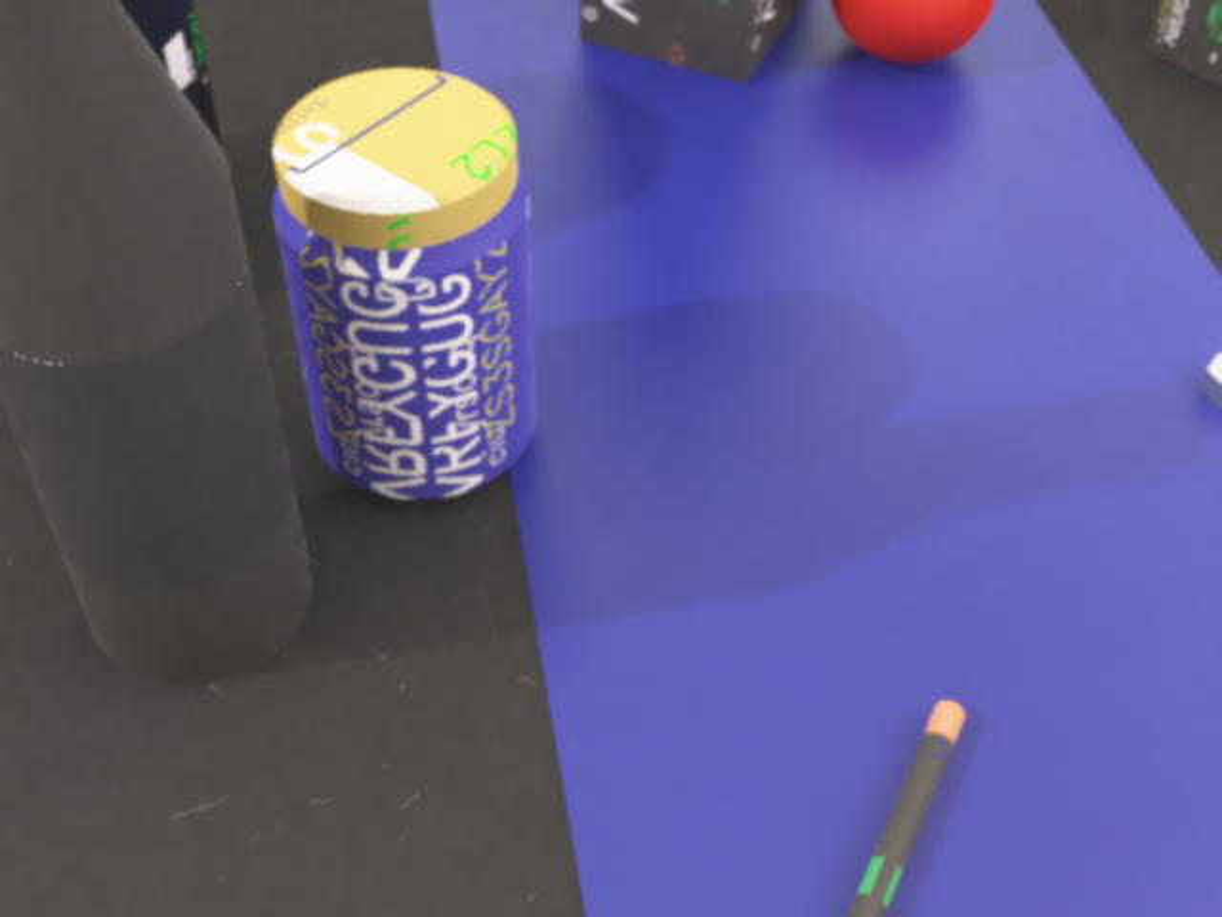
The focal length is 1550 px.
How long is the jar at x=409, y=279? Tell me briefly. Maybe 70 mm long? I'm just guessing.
Approximately 117 mm.

